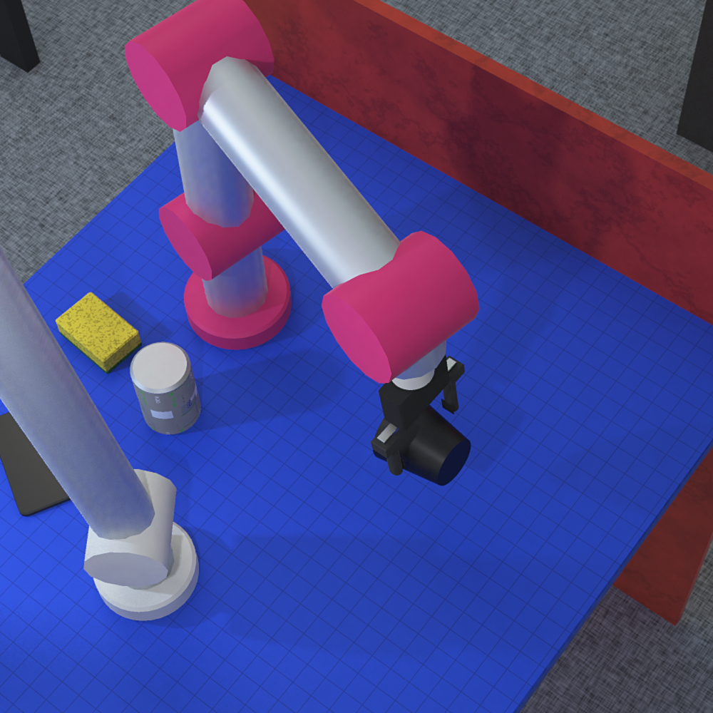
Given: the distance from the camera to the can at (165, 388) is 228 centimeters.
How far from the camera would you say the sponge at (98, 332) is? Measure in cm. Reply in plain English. The camera is 246 centimeters from the sponge at (98, 332).
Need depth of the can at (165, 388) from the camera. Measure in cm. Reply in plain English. The answer is 228 centimeters.
